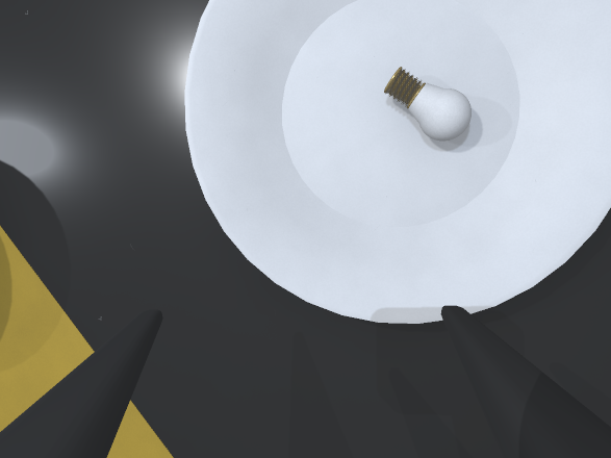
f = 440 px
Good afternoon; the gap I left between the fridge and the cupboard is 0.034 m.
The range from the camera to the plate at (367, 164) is 0.22 m.
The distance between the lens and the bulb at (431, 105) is 0.194 m.
